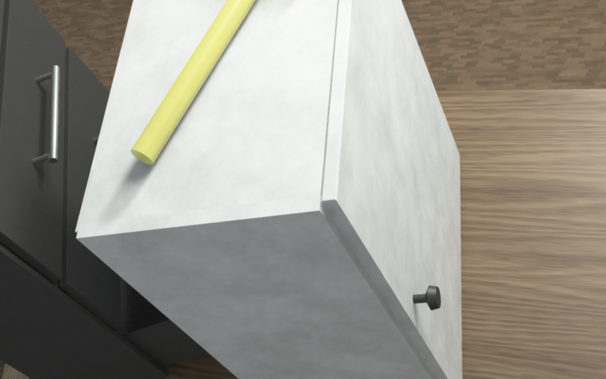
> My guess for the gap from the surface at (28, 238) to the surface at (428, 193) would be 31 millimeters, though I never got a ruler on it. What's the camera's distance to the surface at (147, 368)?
1325 millimeters.
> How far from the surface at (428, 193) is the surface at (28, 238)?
500 millimeters.
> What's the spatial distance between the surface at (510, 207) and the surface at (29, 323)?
701 millimeters.
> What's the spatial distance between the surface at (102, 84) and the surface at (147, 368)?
2075 millimeters.
